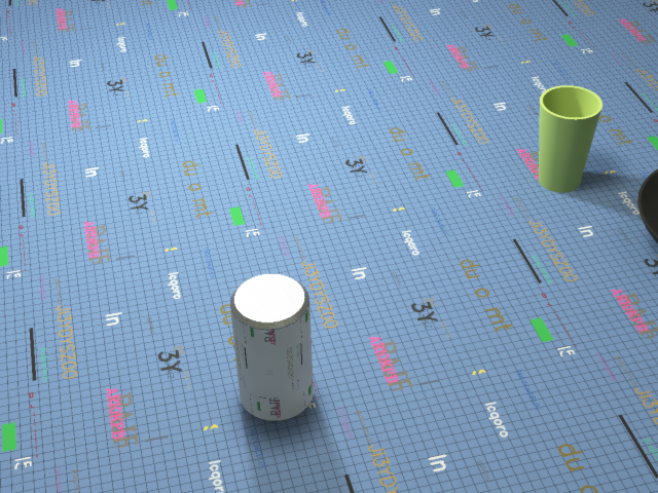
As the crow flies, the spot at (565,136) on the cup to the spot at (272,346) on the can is 17.1 inches.
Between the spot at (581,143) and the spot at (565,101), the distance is 2.3 inches.
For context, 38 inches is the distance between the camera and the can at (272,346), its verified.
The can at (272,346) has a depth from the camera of 38 inches.
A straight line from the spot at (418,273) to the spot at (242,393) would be 10.5 inches long.
